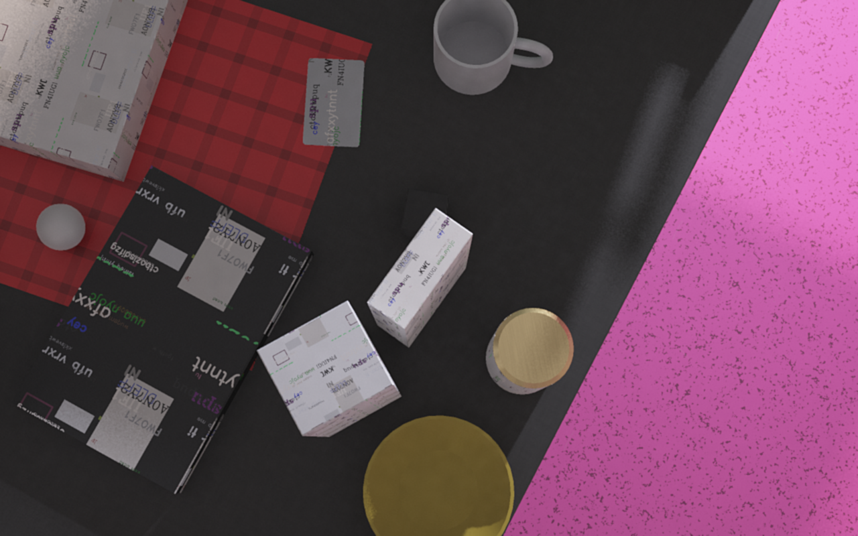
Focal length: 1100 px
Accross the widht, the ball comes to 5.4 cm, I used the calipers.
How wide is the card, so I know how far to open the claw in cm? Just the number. 6.9
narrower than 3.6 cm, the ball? no
